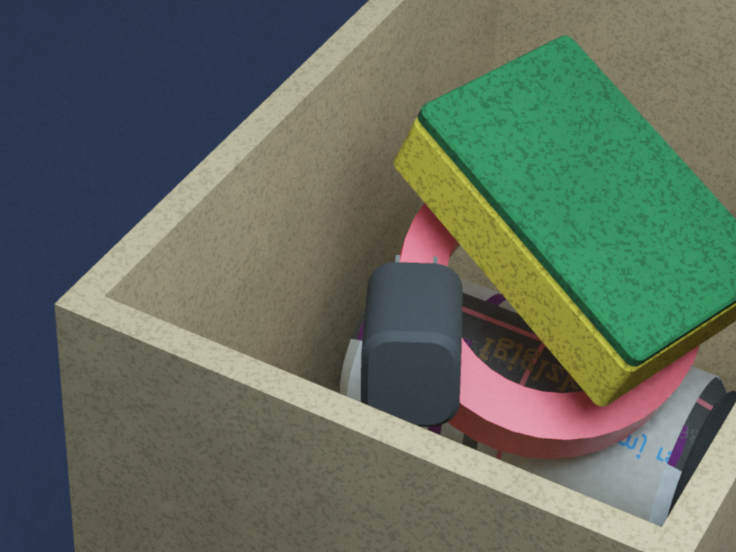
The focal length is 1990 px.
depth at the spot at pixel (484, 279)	34 inches.
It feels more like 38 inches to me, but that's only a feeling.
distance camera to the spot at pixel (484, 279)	34 inches.
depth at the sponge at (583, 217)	26 inches.
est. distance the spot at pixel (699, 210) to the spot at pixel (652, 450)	4 inches.
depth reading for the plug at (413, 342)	24 inches.
